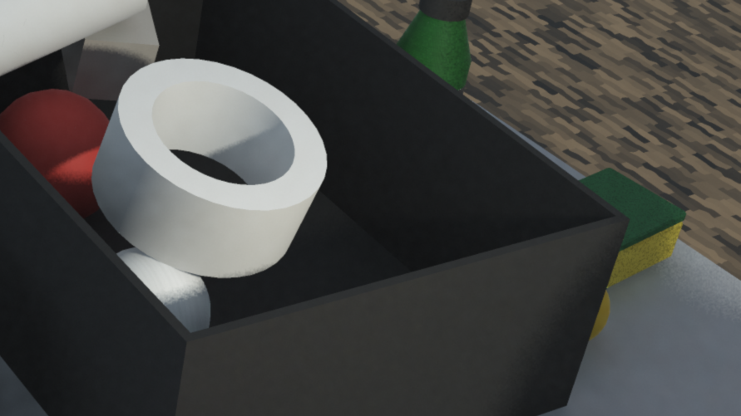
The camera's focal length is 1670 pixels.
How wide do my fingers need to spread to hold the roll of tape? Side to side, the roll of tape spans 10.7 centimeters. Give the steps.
True size = 10.7 cm (as stated)
No estimate is needed, so the answer is 10.7 cm.
